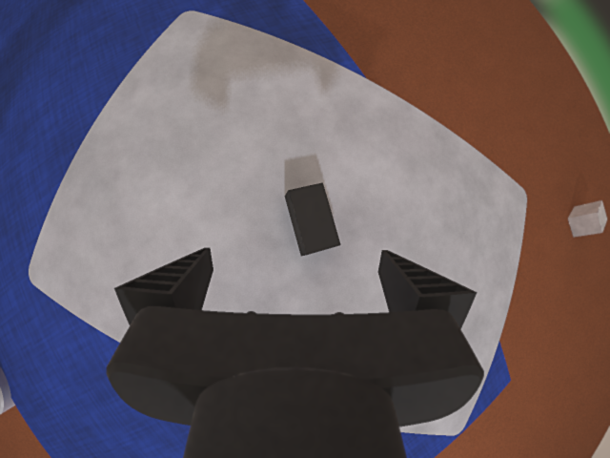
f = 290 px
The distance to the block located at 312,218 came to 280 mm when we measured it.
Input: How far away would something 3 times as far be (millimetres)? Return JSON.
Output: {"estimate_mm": 840}
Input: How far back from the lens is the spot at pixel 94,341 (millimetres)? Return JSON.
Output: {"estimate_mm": 237}
